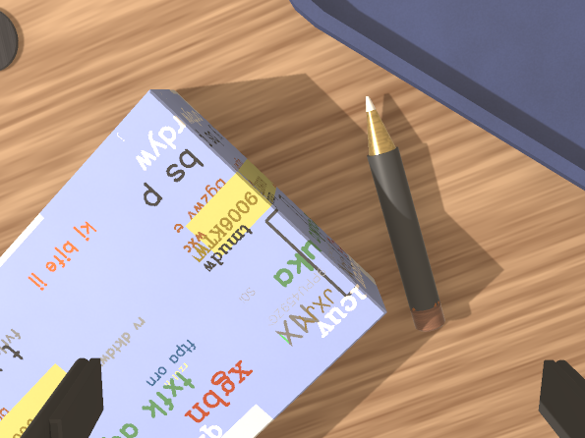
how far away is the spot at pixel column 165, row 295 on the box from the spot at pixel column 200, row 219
30mm.
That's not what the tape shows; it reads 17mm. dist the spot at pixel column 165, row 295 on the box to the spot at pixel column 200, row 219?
17mm.
